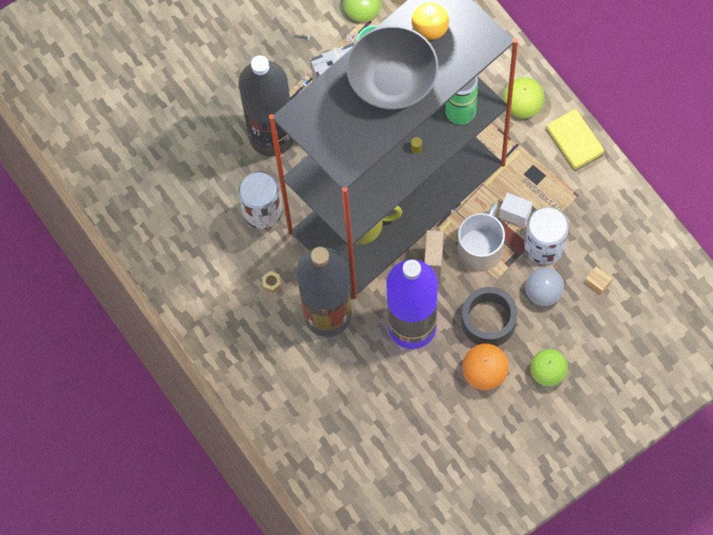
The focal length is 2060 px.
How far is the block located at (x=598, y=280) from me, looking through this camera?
About 3.75 m from the camera.
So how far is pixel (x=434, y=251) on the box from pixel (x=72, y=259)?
About 1.04 m apart.
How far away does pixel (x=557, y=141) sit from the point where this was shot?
About 3.84 m.
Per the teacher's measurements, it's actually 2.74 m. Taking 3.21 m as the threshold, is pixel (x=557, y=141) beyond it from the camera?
no
